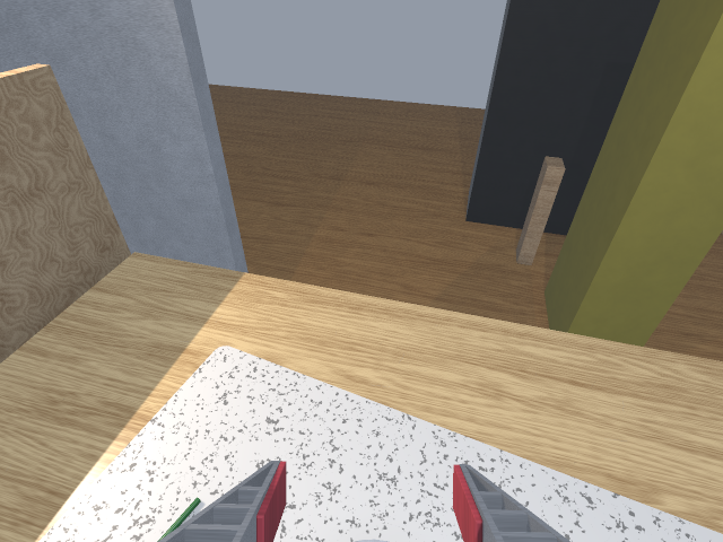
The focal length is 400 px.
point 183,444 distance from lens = 40.4 centimeters
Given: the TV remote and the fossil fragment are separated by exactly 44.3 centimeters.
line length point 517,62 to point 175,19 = 156.4 centimeters
